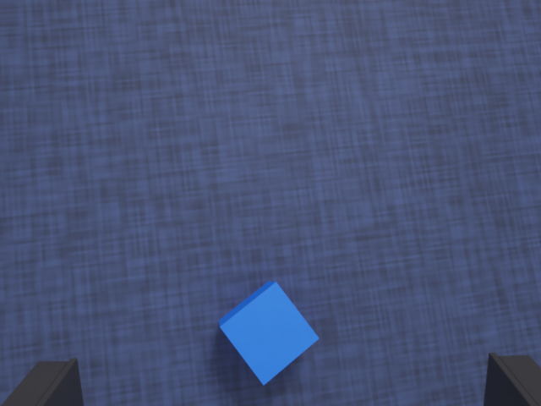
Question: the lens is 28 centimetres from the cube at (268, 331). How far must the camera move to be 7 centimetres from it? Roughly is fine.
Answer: 21 centimetres

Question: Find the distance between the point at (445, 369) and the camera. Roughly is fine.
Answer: 33 centimetres

